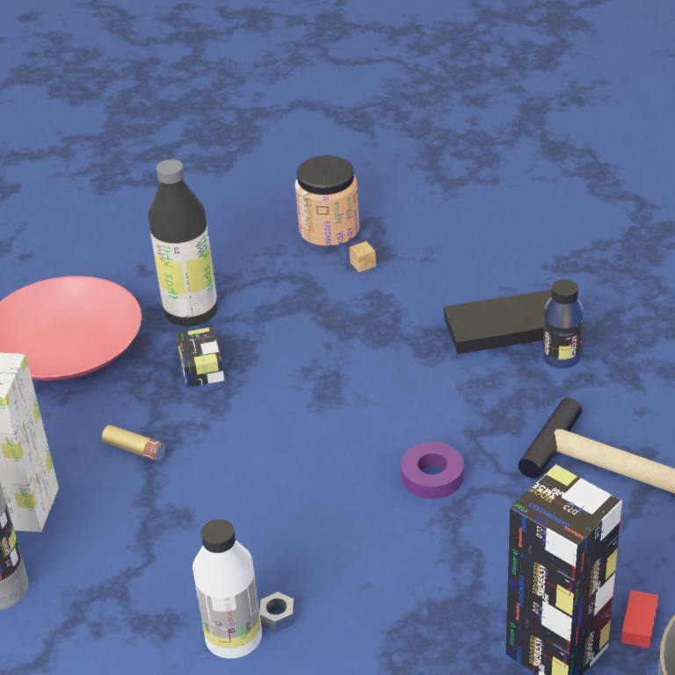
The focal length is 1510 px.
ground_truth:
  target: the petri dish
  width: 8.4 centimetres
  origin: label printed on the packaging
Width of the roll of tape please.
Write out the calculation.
Depth ≈ 160.9 cm
Edges: (402, 470), (463, 470)
Size in pixels = 463 - 402 = 61 px
True size = depth * size in pixels / focal length = 160.9 * 61 / 1510 = 6.5 cm
